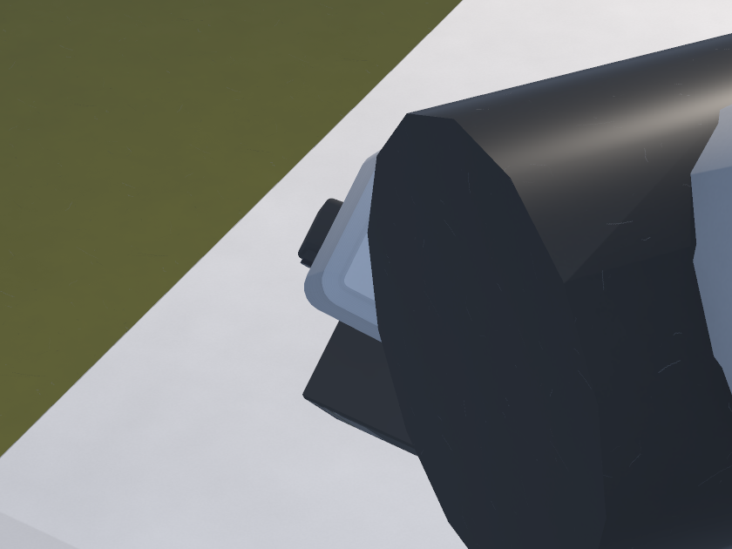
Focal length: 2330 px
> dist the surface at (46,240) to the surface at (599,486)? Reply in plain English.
Approximately 183 cm.
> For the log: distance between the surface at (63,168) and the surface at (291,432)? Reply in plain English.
Estimated: 148 cm.
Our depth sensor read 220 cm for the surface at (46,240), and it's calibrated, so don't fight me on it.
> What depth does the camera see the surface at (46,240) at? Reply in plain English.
Based on your figure, 220 cm.
